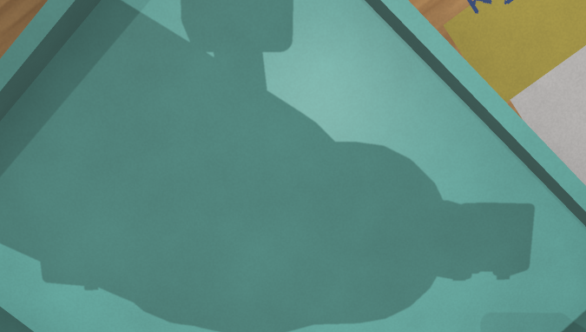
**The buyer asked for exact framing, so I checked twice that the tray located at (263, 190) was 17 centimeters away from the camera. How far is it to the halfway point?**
8.5 centimeters

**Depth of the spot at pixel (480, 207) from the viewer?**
17.3 centimeters

